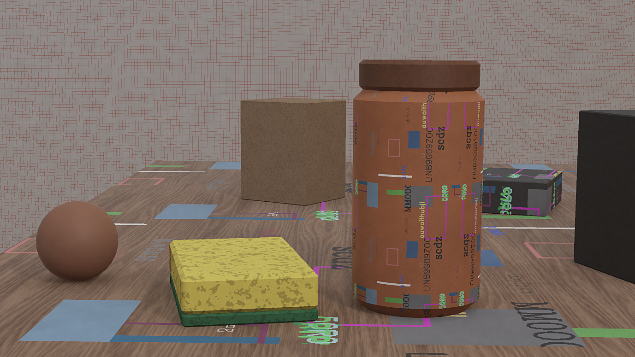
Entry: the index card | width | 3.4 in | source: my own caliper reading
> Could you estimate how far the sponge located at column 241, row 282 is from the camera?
Approximately 19.5 in.
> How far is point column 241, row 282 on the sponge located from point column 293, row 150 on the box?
The distance is about 15.6 in.
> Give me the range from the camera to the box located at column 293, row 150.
34.9 in.
